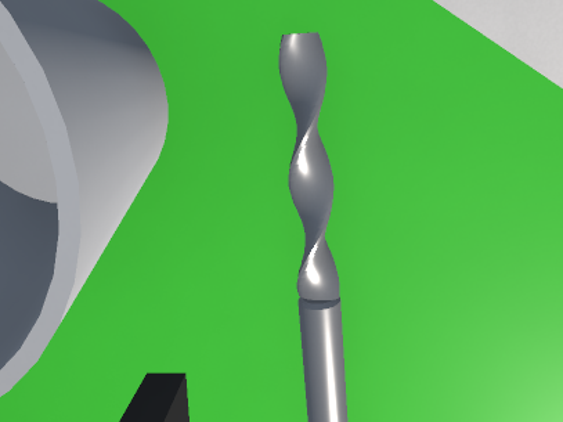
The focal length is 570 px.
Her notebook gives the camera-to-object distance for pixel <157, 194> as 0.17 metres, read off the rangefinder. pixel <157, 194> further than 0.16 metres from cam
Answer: yes
